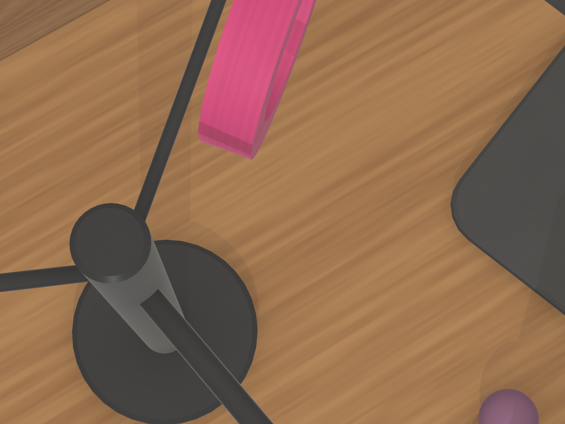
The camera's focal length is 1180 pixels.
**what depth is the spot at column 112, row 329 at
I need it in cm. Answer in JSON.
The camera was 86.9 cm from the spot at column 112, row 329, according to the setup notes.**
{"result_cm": 86.9}

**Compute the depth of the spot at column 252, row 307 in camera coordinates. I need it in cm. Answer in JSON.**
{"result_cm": 87.8}

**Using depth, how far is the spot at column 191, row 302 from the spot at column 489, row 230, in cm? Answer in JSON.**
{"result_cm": 23.2}

